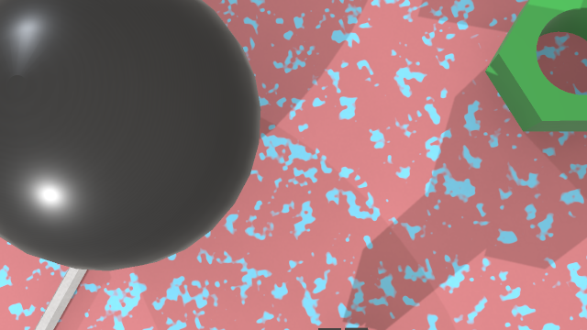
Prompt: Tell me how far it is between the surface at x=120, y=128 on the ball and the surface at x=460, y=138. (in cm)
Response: 9

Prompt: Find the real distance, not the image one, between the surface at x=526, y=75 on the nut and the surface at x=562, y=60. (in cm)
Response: 2.3

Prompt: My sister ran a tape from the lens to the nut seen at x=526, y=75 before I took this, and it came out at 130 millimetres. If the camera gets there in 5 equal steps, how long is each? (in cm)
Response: 2.6

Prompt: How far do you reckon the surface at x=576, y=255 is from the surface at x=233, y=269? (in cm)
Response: 9

